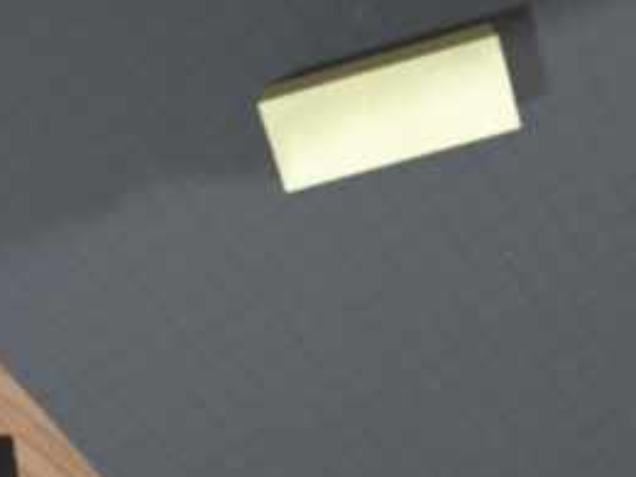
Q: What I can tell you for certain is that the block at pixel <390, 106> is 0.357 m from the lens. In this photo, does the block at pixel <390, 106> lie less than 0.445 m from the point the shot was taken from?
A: Yes
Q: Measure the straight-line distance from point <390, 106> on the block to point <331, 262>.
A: 0.074 m
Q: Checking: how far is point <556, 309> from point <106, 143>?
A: Straight line: 0.182 m.
